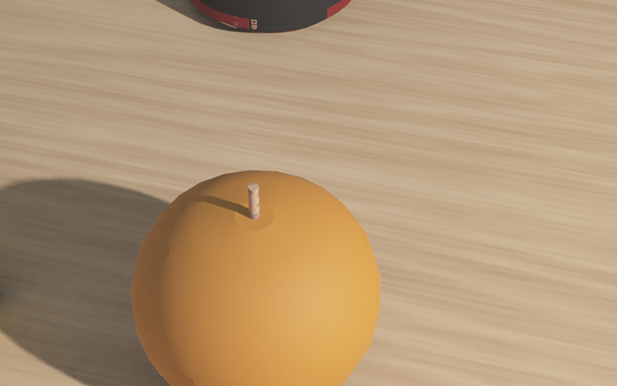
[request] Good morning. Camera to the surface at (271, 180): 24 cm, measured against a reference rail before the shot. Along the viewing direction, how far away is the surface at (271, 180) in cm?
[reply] You said it's 24 cm.
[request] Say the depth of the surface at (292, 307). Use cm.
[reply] The depth is 22 cm.
